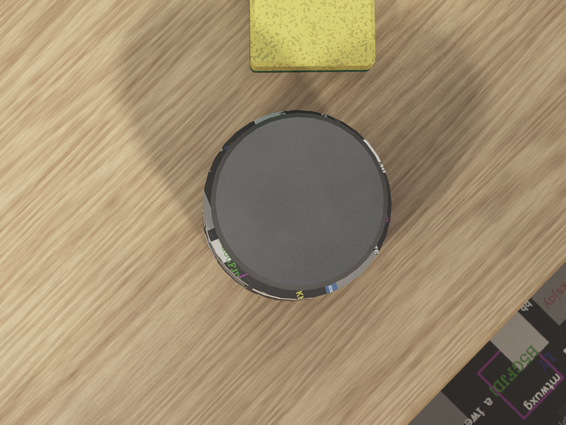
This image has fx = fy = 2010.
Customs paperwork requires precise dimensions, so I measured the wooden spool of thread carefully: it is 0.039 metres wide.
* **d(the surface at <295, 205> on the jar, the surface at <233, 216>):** 0.026 metres
